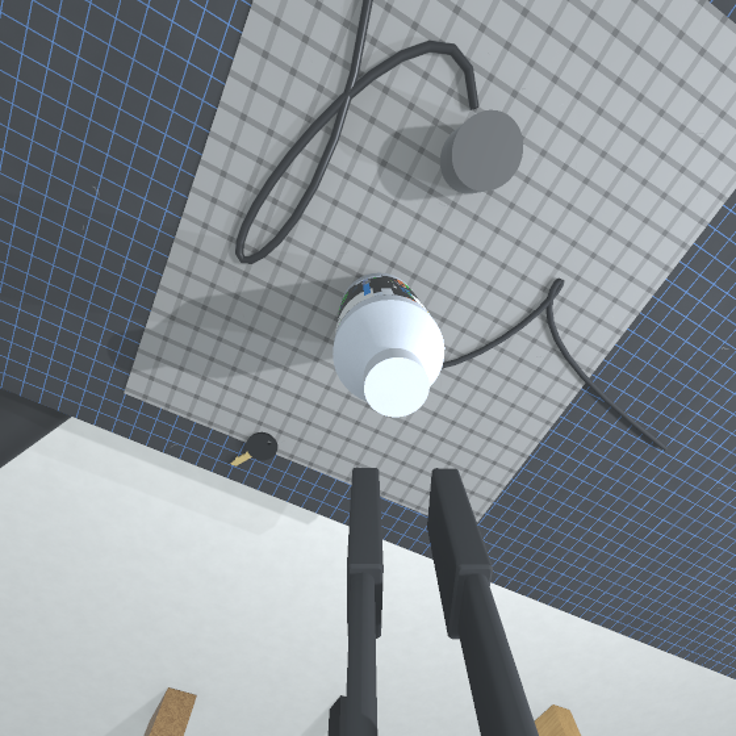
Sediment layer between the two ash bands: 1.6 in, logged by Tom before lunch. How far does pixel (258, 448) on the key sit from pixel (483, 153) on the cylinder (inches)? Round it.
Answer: 11 in
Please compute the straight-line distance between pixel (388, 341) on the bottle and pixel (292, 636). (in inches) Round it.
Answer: 81 in
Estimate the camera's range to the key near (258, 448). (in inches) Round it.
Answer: 14 in
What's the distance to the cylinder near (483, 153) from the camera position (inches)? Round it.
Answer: 10 in
